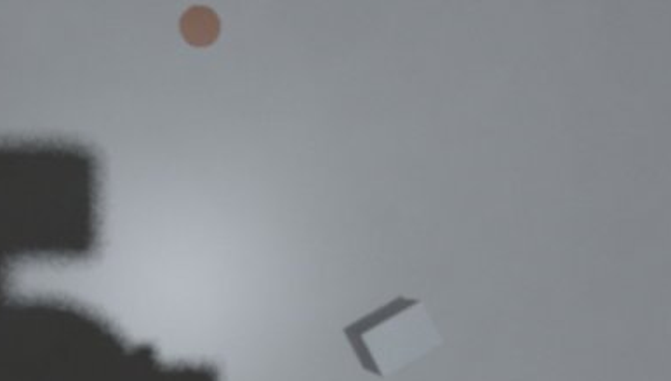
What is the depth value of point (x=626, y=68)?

45 cm.

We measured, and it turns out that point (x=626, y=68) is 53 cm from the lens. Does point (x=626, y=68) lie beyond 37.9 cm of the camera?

Yes.

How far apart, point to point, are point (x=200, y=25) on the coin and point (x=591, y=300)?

27.5 cm.

